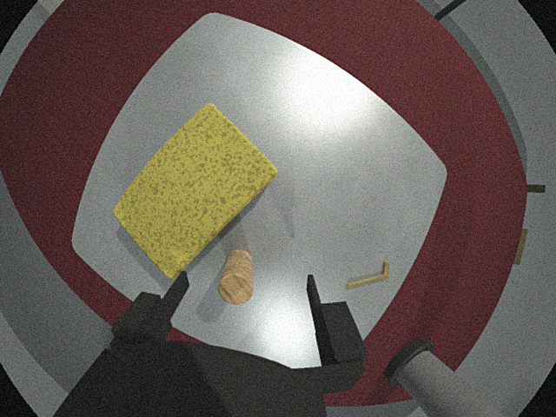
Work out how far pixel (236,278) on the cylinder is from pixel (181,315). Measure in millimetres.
102 mm
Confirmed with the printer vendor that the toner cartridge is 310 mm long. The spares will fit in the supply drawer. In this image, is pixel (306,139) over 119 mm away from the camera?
yes
